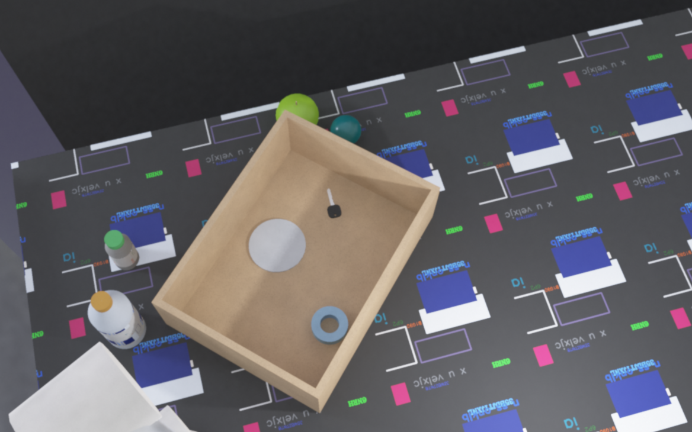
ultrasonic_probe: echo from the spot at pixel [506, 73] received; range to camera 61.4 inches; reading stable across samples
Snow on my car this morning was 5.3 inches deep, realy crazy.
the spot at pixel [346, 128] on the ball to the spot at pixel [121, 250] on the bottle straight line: 17.6 inches.
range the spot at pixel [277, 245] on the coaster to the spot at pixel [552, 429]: 21.6 inches.
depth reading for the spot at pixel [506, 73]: 61.4 inches.
